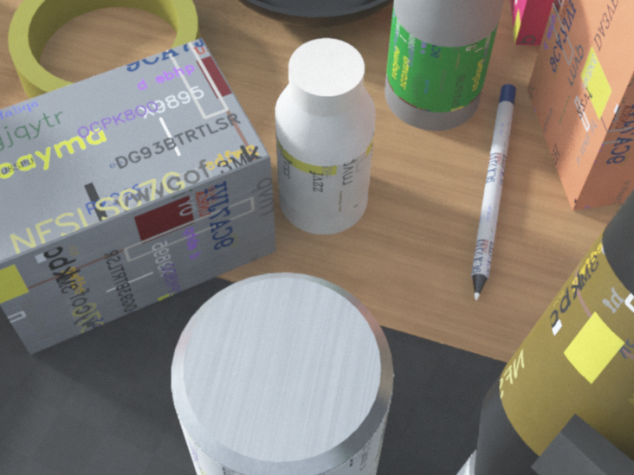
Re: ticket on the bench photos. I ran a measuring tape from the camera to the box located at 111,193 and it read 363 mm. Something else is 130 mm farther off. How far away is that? 493 mm.
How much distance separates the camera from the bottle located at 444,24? 412 mm.
